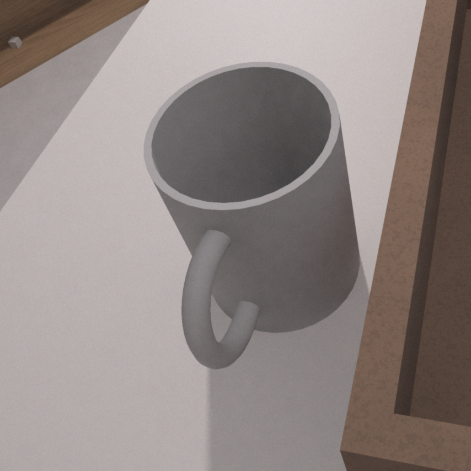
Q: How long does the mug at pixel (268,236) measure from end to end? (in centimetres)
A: 11.5 cm
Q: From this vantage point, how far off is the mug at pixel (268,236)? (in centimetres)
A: 23.1 cm
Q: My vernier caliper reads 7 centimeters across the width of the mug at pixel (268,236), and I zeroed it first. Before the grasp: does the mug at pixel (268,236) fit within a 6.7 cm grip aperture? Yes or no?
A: no
